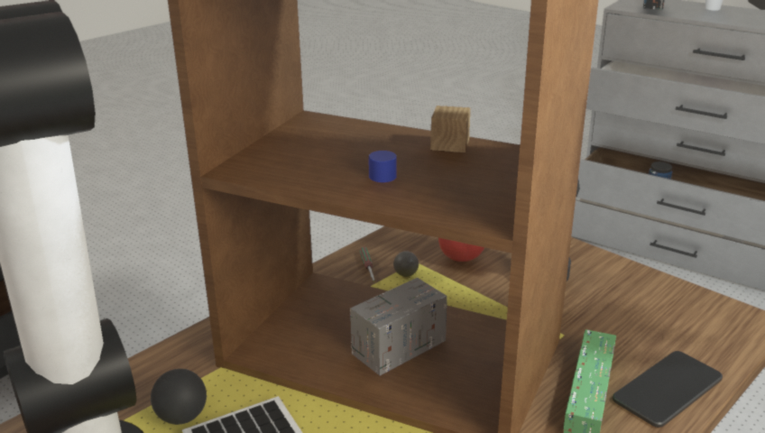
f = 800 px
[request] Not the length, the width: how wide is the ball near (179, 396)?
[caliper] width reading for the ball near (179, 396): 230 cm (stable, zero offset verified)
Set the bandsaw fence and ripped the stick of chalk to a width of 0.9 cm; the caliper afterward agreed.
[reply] It looks closer to 6.7 cm, so I'd double-check that 230 cm.
